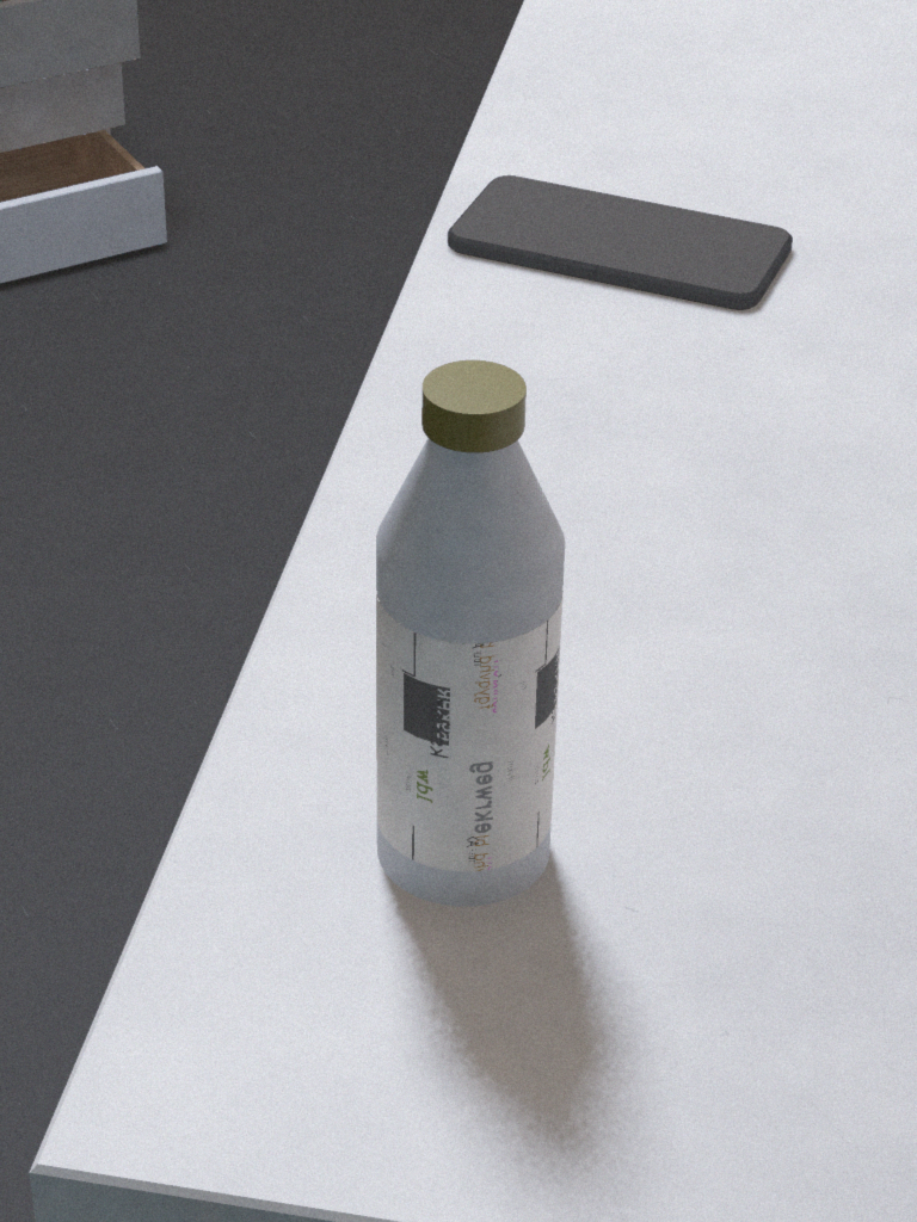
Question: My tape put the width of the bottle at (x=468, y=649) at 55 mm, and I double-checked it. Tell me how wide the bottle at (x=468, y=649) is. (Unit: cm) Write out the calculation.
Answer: Actual span = 5.5 cm, as given
So the width is 5.5 cm.
